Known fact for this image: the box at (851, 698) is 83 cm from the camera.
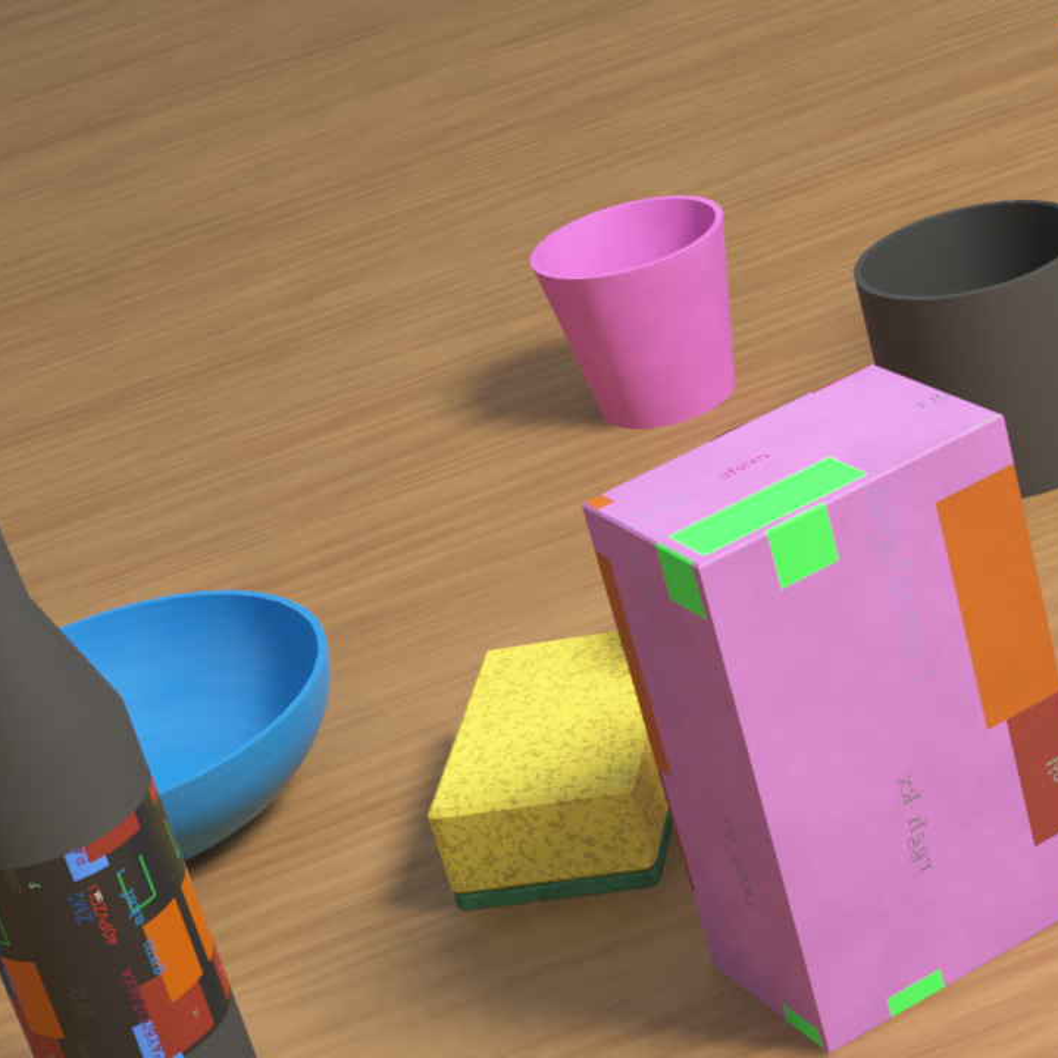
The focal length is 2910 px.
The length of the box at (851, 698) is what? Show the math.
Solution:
Distance ≈ 83.0 cm, as given
Endpoints: (777, 409), (943, 987)
Apparent size = √((943 - 777)² + (987 - 409)²) = 601 px
Physical size = distance · apparent size / focal length = 83.0 · 601 / 2910 = 17.1 cm
